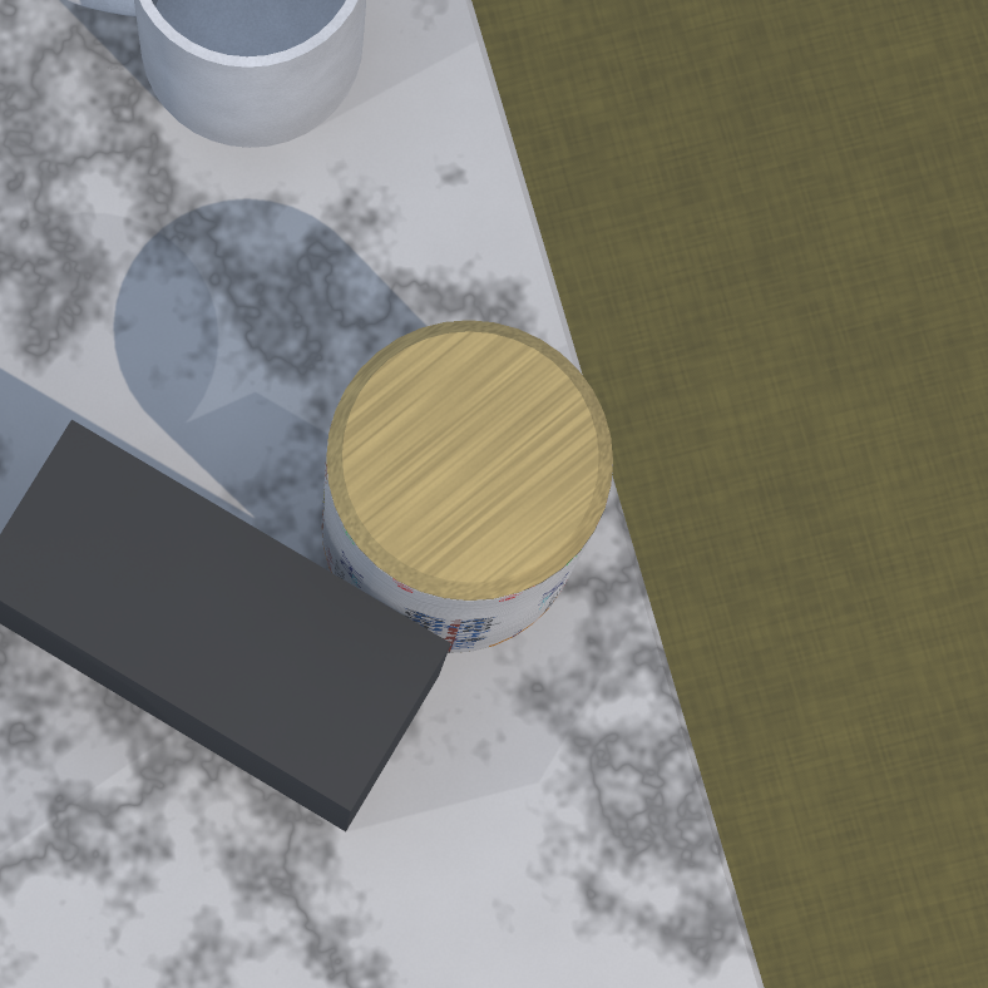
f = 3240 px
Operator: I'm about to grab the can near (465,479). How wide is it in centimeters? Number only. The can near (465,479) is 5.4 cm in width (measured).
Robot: 5.4
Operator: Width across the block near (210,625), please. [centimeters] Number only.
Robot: 4.5
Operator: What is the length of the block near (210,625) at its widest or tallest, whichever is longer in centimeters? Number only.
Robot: 8.8
